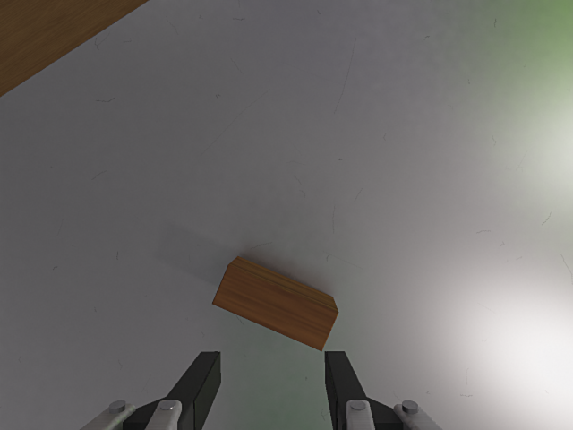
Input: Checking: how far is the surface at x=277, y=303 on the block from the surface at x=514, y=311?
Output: 8.1 inches
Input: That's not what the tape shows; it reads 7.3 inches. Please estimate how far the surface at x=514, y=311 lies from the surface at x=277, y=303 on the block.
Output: 7.3 inches
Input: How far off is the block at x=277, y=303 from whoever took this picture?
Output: 9.3 inches
